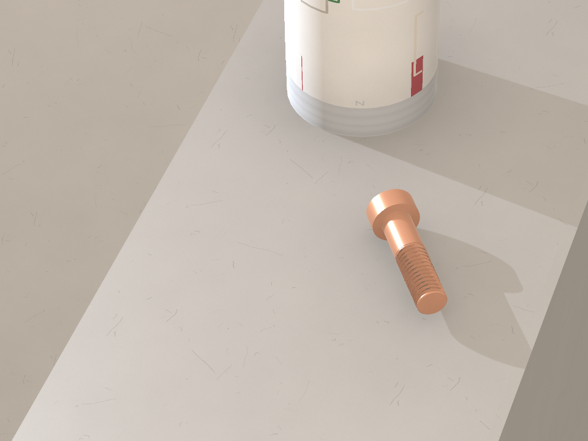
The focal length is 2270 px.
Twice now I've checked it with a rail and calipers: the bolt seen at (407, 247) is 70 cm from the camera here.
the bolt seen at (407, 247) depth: 70 cm
